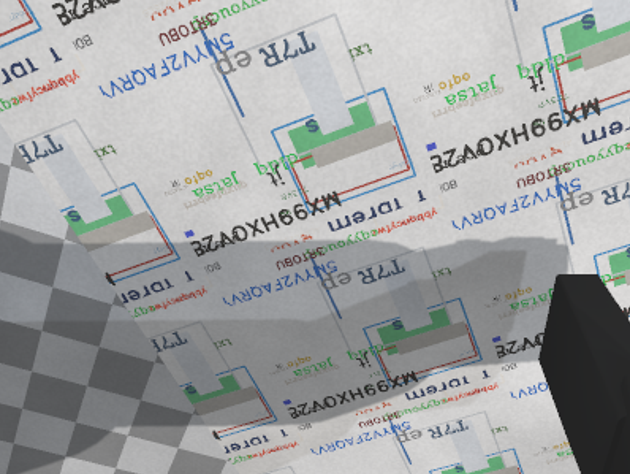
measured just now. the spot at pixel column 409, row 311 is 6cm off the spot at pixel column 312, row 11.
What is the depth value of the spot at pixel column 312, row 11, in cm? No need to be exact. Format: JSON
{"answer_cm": 12}

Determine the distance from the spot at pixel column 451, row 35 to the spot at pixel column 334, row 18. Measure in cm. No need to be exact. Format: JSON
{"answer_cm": 2}

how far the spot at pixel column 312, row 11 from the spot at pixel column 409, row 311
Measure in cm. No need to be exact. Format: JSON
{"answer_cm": 6}

